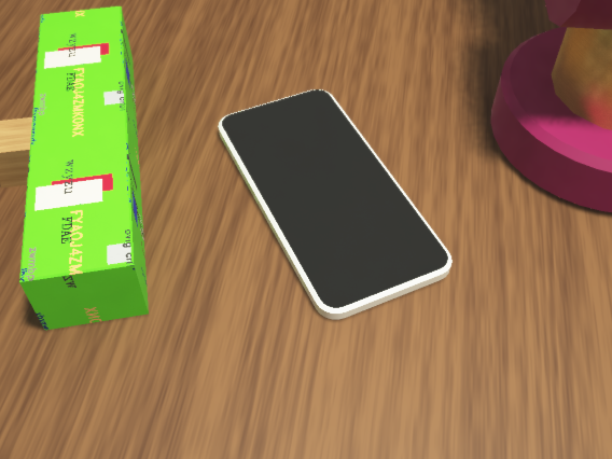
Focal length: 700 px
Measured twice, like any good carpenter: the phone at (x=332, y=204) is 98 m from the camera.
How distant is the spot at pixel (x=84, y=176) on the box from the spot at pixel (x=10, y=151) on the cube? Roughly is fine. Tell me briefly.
0.06 m or so.
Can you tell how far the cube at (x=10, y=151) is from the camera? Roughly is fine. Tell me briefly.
I'd say 0.36 m.
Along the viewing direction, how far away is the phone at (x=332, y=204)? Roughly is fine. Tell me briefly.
Roughly 0.36 m. The 98 m figure must have the wrong number or unit.
